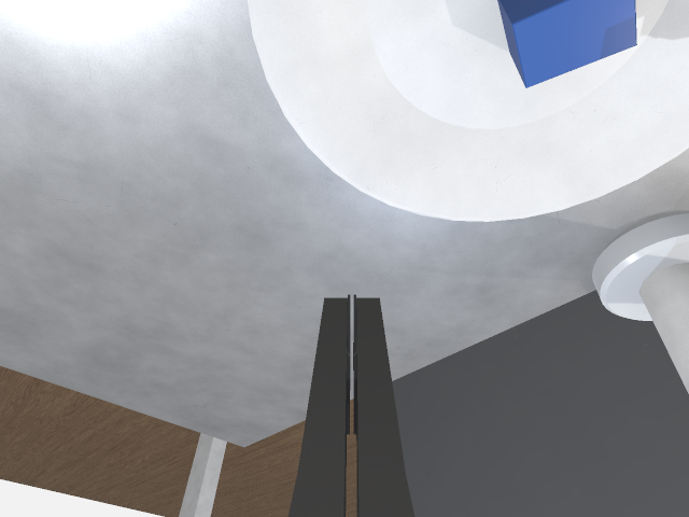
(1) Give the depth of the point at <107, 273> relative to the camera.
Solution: around 0.353 m
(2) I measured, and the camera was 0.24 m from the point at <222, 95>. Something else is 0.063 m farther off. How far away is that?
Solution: 0.303 m
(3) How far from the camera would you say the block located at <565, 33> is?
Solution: around 0.172 m
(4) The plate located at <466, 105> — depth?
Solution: around 0.233 m
